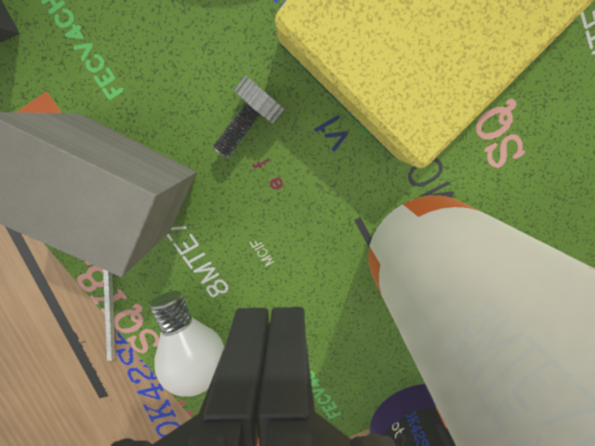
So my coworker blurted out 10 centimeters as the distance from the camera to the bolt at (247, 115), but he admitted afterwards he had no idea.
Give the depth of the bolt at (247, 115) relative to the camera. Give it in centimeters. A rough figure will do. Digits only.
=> 13
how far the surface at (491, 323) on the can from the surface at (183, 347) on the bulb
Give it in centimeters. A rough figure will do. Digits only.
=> 12
